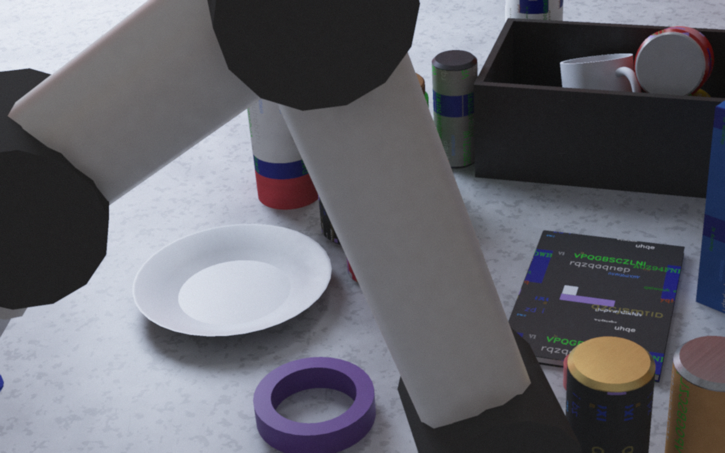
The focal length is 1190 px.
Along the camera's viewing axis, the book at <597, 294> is 117.7 cm out.
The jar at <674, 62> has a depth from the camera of 132.4 cm.
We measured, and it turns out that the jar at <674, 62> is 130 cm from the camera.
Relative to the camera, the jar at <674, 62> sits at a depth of 130 cm.
